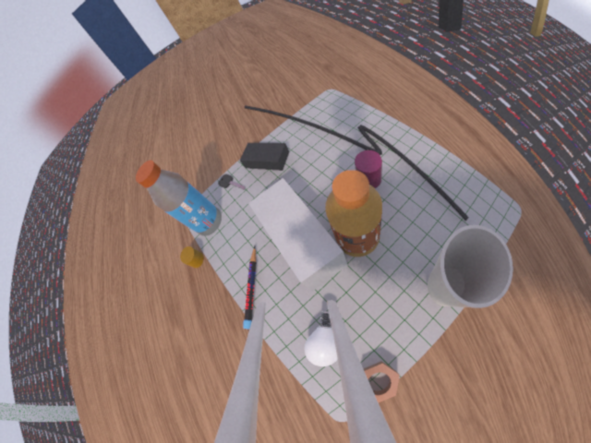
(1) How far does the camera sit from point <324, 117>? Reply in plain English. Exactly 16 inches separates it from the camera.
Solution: Point <324, 117> sits 16 inches from the camera.
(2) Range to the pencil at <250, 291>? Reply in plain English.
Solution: Measured from the camera, the pencil at <250, 291> is 12 inches away.
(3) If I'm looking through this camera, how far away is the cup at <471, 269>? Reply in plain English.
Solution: In camera coordinates, the cup at <471, 269> has a depth of 8.8 inches.
